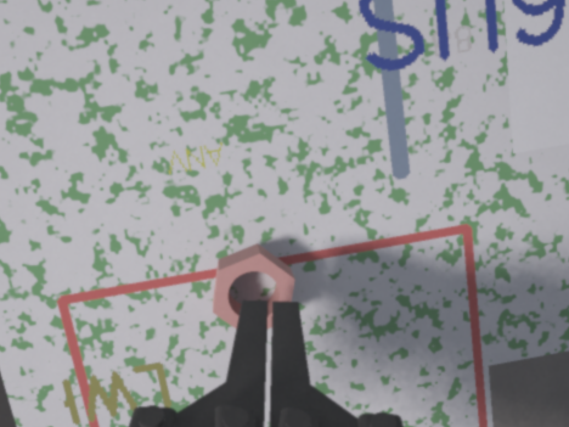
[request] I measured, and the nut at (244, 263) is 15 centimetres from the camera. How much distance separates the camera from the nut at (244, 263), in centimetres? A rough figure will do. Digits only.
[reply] 15
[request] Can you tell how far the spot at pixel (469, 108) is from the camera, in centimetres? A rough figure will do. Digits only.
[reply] 16
